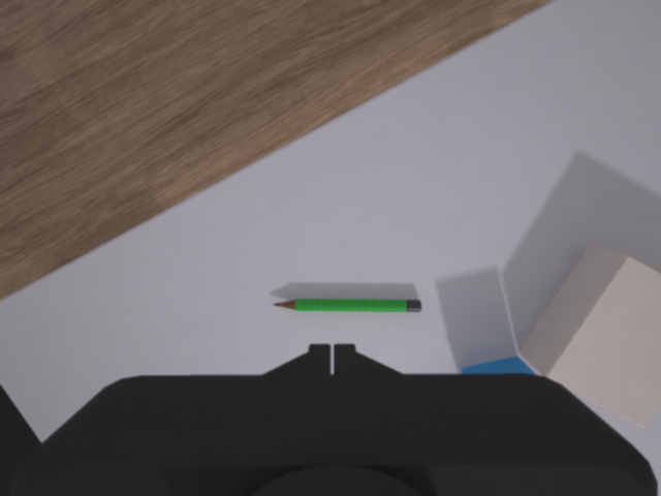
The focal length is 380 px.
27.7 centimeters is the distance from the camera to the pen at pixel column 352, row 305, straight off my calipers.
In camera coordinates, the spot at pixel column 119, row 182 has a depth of 115 centimeters.
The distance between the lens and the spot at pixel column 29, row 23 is 108 centimeters.
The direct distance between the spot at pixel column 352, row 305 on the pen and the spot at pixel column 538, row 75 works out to 20.1 centimeters.
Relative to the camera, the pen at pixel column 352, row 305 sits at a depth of 27.7 centimeters.
